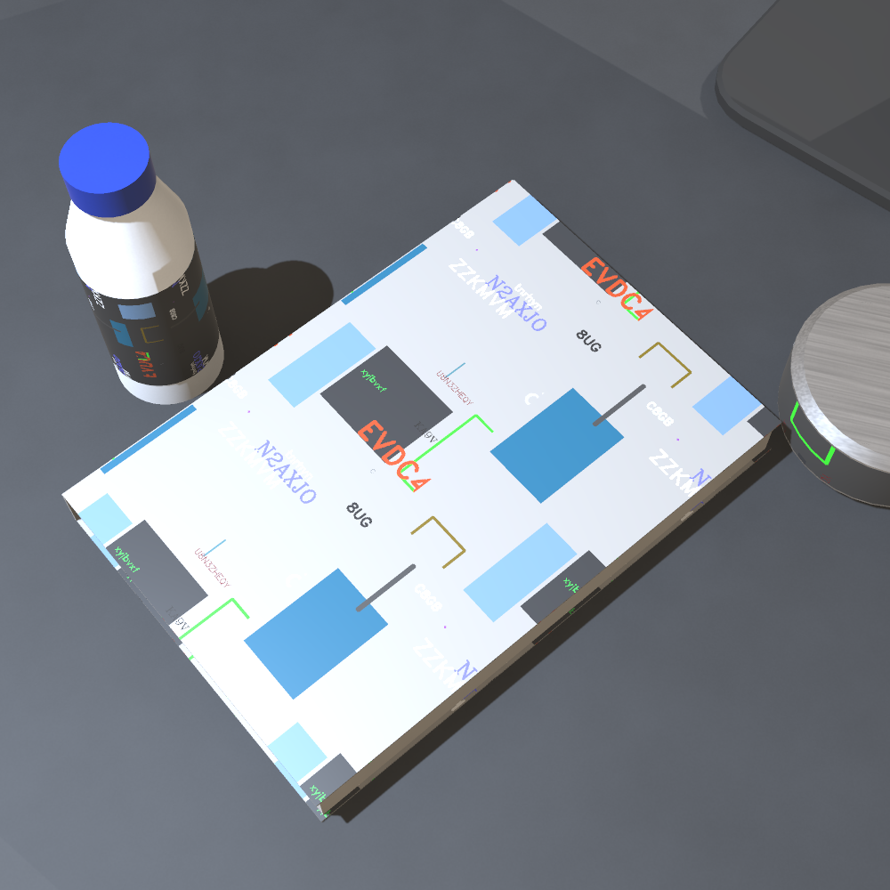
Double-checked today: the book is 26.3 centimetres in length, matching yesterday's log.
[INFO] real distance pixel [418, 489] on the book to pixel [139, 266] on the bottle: 15 centimetres.
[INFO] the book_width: 17.9 centimetres.
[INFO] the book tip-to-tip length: 26.3 centimetres.
